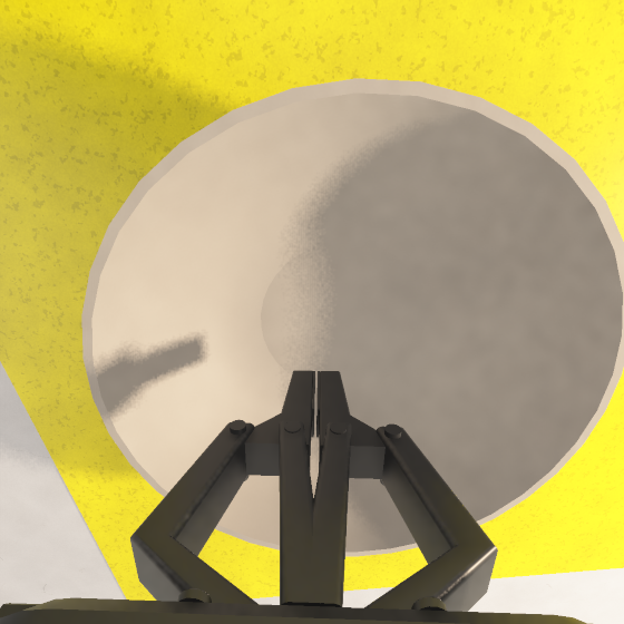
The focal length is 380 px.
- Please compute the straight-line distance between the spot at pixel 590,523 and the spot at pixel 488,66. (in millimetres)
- 262 mm
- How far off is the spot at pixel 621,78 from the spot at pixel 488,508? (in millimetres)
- 169 mm
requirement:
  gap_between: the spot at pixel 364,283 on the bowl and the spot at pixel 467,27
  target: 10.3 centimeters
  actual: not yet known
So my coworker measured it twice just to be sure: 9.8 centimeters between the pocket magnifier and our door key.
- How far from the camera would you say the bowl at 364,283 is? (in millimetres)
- 164 mm
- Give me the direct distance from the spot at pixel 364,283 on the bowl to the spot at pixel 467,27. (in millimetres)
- 96 mm
